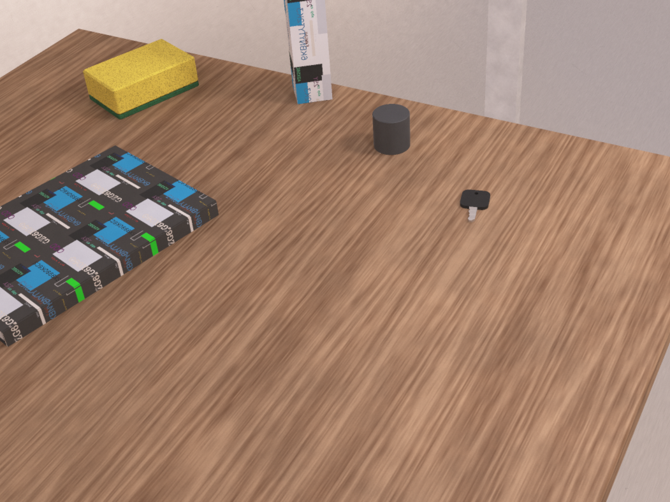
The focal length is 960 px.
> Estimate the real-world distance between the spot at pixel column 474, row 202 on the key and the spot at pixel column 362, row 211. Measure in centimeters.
10.9 centimetres
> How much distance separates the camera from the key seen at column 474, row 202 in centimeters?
93 centimetres
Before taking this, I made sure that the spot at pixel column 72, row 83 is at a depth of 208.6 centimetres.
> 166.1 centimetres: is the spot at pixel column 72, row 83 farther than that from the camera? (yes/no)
yes
